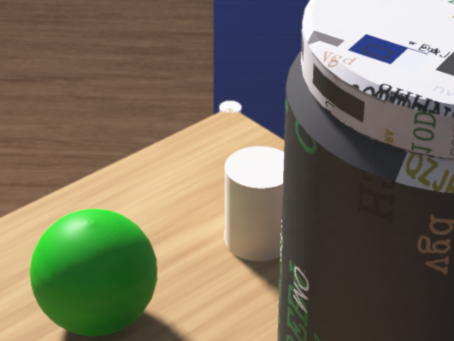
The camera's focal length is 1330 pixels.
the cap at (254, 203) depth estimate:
441 millimetres
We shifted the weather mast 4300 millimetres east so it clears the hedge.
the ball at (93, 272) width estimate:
39 millimetres
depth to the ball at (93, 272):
398 millimetres
